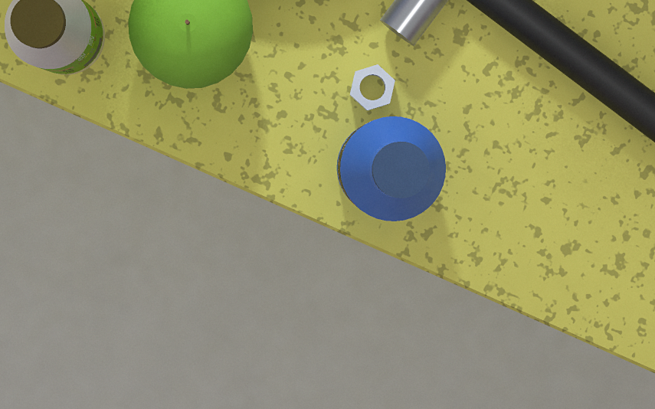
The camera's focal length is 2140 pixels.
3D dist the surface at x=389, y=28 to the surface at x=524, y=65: 0.09 metres
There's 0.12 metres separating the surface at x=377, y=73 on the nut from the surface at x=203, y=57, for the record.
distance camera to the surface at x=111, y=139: 2.01 metres
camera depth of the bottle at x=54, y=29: 1.21 metres
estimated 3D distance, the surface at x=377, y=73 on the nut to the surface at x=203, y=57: 0.12 metres
